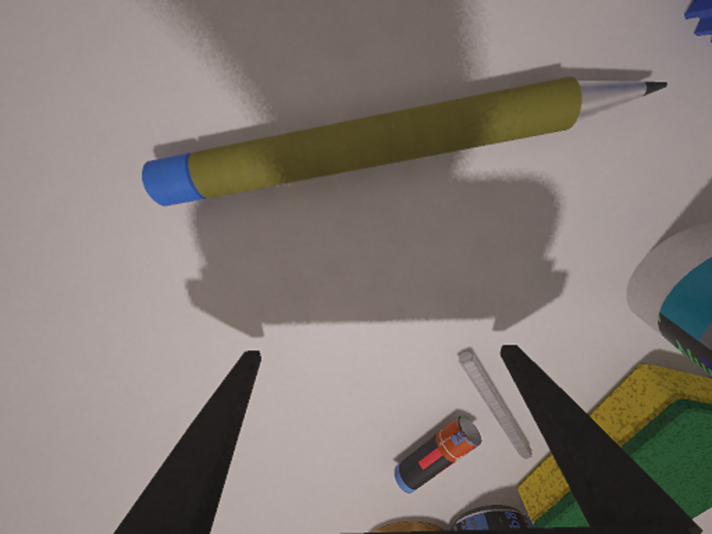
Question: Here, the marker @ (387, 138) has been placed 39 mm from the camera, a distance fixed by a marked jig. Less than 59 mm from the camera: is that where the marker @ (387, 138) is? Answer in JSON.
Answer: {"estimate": true}

